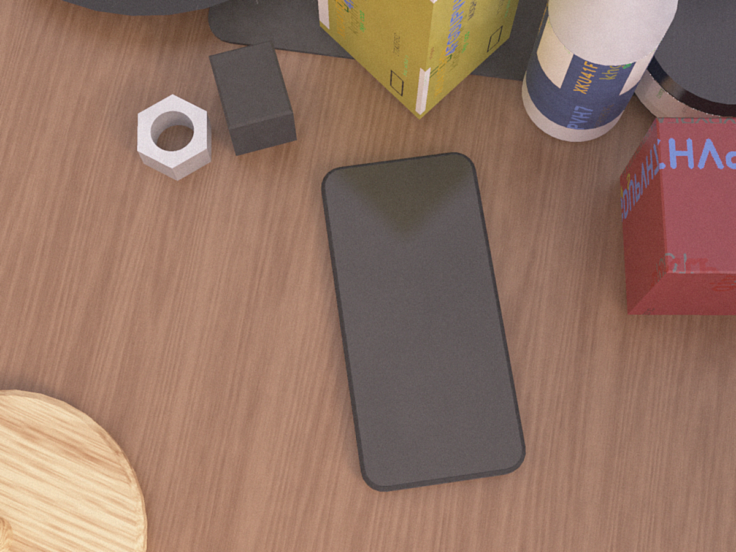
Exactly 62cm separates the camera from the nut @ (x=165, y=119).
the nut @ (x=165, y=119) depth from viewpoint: 62cm.
